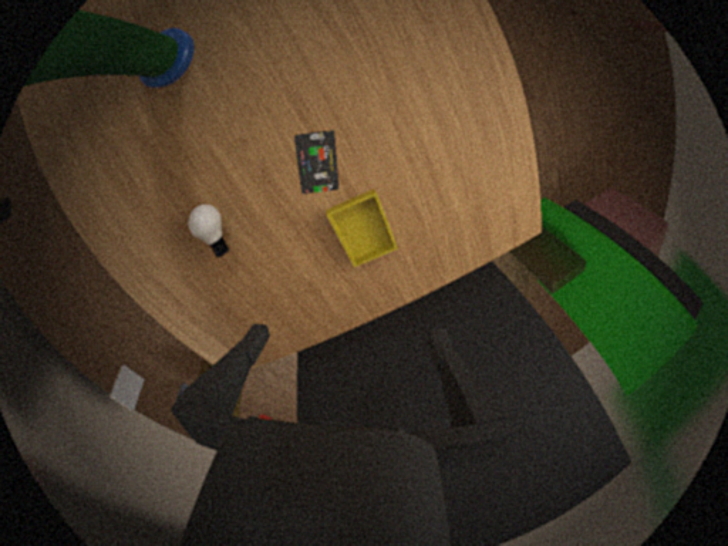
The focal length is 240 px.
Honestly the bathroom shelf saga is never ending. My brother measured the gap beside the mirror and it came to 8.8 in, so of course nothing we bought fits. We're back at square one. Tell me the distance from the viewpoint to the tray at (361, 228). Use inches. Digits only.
14.4
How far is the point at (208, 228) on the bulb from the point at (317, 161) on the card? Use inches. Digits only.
6.9
